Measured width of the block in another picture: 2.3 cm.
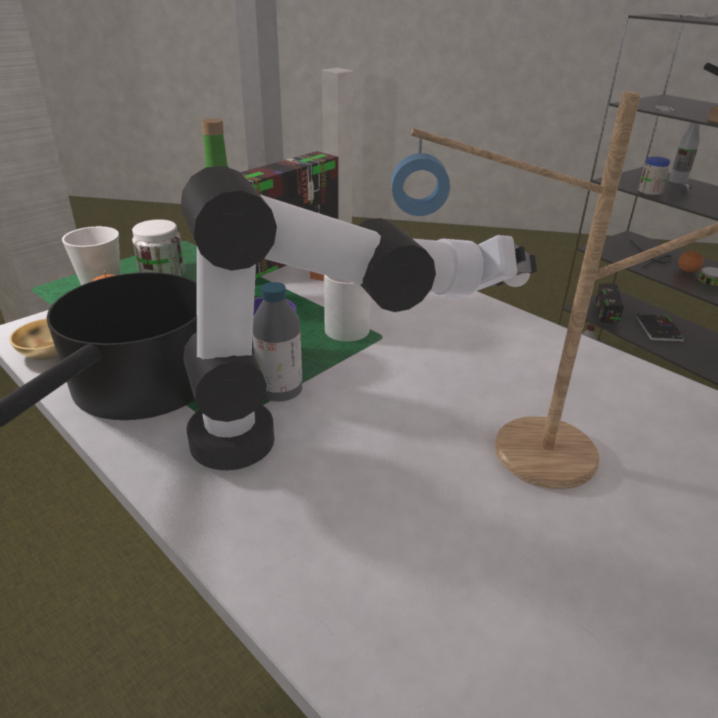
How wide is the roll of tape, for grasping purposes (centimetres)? 5.1
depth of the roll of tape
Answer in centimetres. 56
